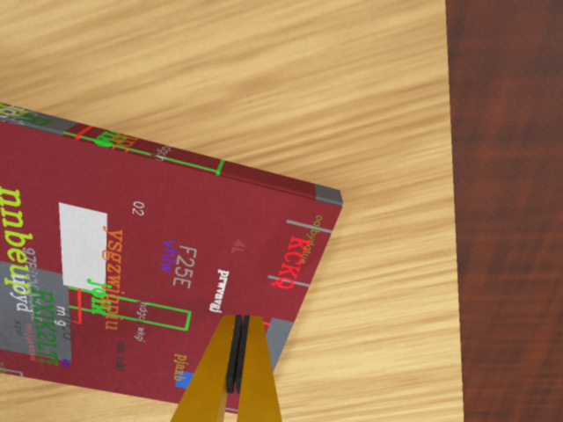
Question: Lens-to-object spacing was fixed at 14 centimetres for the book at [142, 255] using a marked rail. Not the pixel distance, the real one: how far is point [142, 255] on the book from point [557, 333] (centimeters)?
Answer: 19.6

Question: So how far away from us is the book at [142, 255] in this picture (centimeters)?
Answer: 14

